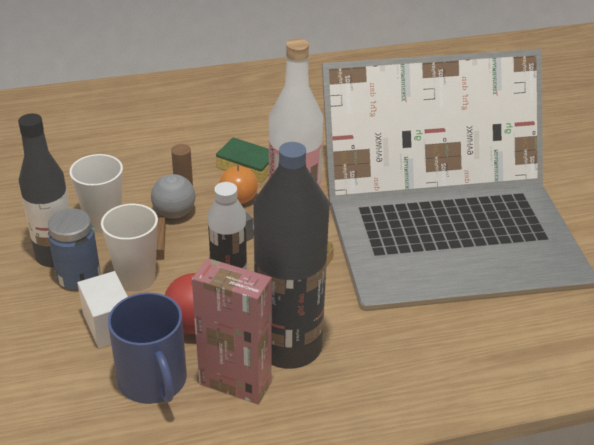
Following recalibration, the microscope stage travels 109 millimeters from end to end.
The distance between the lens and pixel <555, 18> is 3479 millimeters.
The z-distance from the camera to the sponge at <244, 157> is 1499 millimeters.
